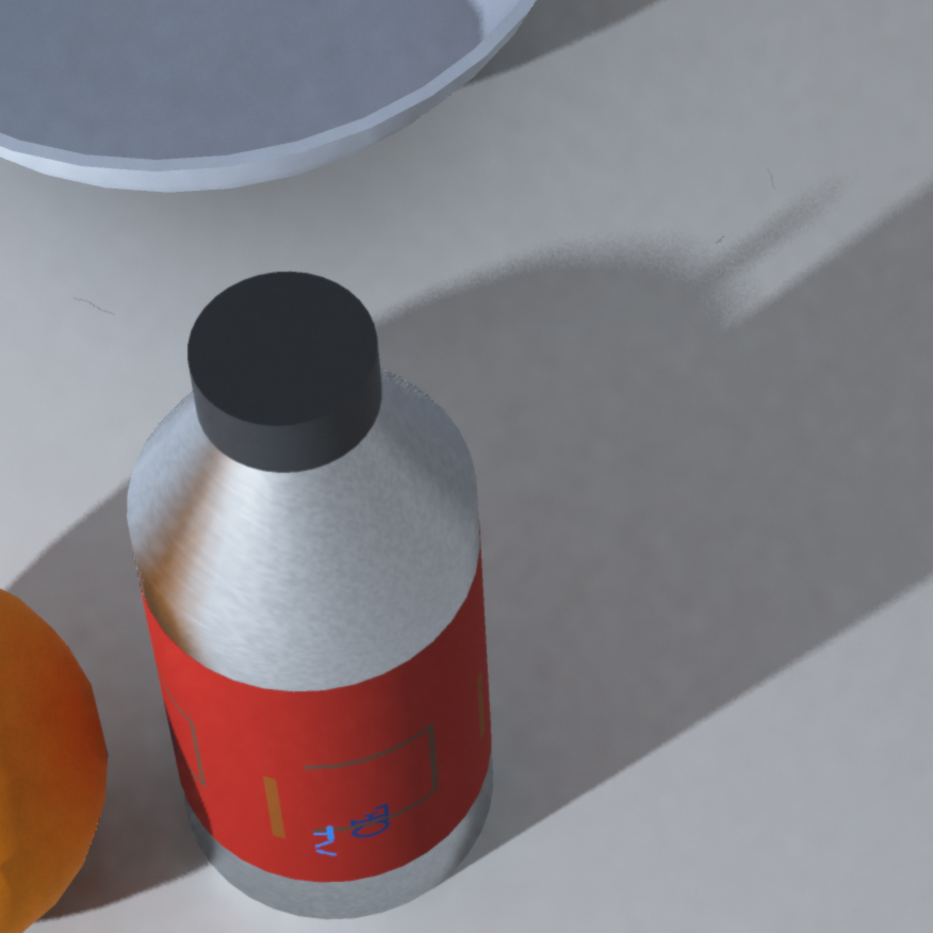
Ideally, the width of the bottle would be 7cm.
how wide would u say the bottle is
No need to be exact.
About 6cm
